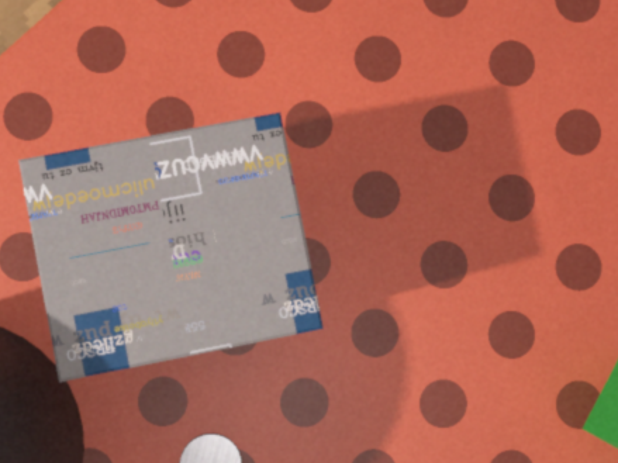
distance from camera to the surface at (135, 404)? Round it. approx. 24 cm
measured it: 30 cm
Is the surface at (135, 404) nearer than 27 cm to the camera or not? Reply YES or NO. NO
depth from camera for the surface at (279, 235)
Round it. approx. 23 cm
